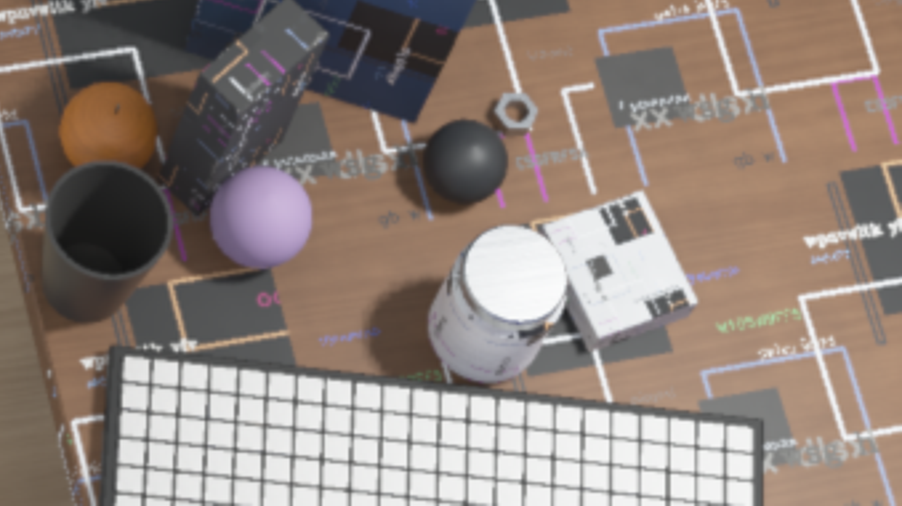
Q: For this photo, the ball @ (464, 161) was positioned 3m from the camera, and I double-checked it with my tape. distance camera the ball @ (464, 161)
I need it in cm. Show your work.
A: Depth ≈ 300.0 cm (from the question)
No estimate is needed, so the answer is 300.0 cm.
